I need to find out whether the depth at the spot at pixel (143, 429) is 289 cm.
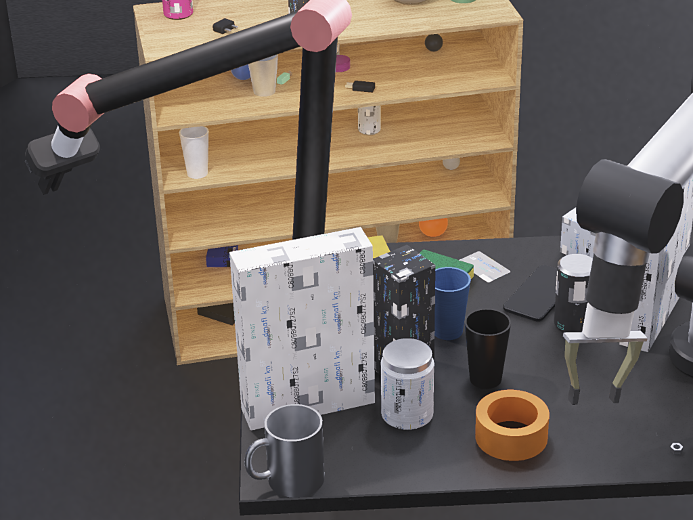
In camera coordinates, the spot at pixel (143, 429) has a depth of 341 cm.
